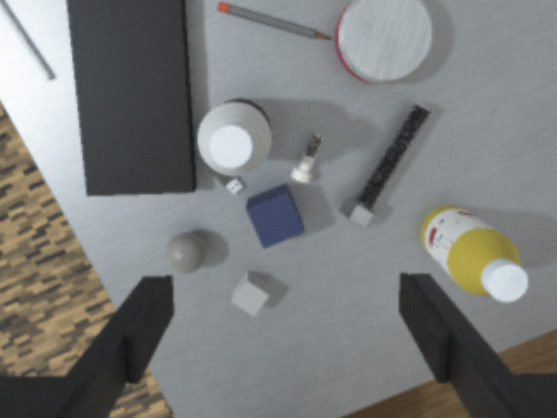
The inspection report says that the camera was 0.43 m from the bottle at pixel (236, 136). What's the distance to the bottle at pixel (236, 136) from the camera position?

0.43 m.

